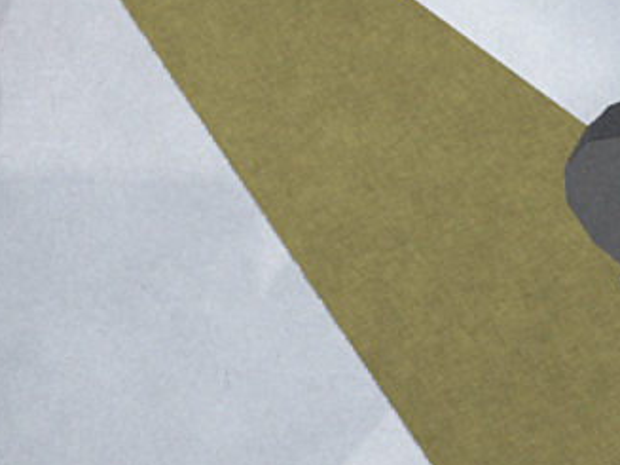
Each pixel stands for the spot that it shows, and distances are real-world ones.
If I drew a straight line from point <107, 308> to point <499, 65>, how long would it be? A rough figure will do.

4 feet.

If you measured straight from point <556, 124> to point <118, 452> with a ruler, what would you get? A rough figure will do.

4 feet.

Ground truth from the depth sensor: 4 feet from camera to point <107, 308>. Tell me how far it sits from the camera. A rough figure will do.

4 feet.

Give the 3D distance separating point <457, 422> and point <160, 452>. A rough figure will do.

3 feet.

